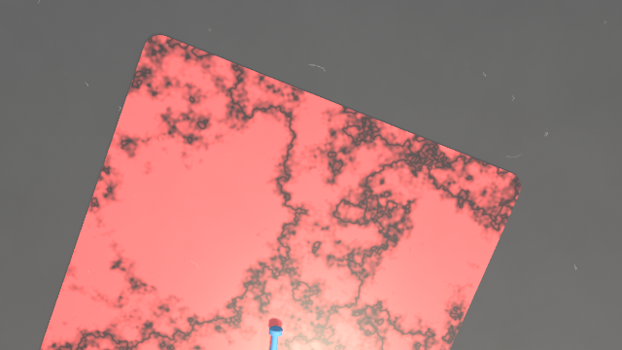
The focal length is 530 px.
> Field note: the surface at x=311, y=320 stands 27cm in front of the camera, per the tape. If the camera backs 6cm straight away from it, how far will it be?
That would be 33cm.
